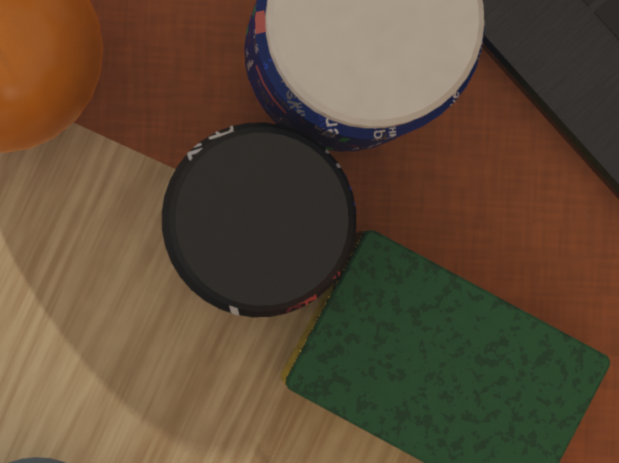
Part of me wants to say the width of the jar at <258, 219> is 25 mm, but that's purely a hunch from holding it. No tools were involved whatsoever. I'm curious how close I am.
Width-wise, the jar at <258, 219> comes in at 65 mm.
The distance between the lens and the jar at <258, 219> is 625 mm.
